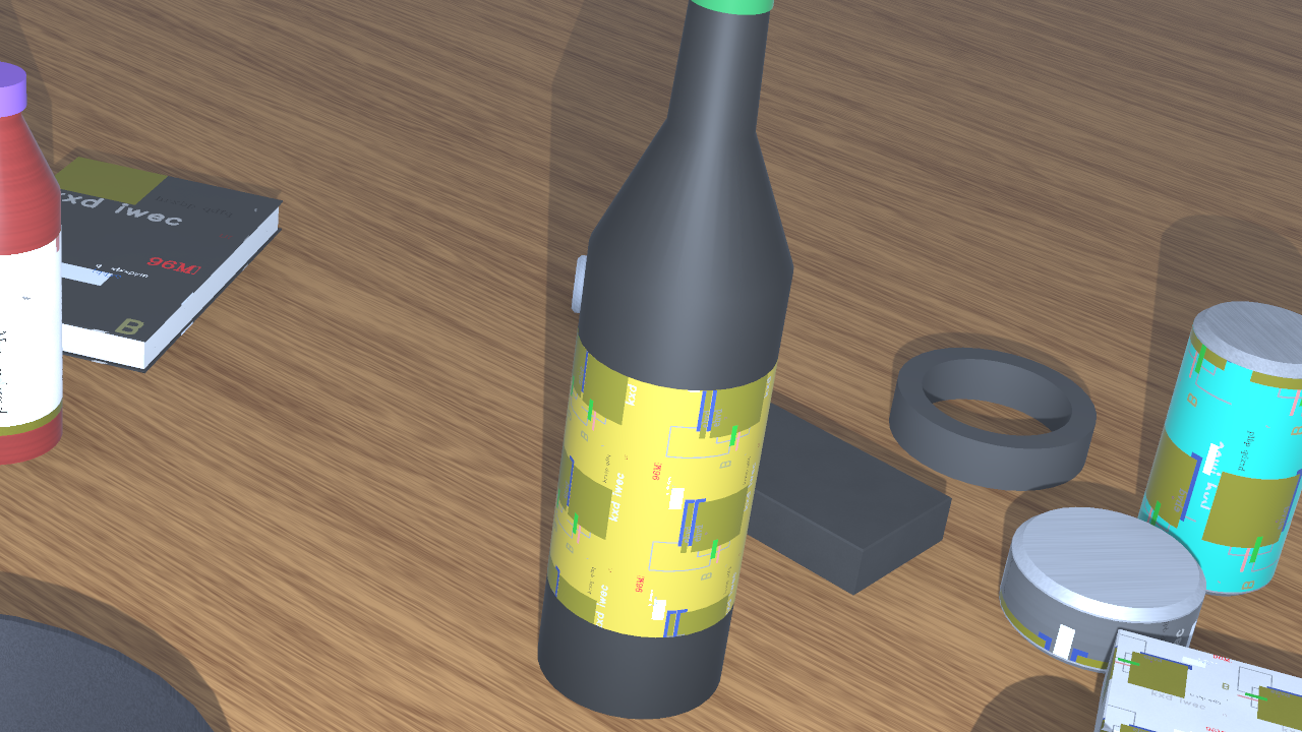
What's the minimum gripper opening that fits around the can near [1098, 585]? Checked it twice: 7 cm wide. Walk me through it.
True size = 7.0 cm (from the question)
There's nothing to calculate: the width is 7.0 cm.
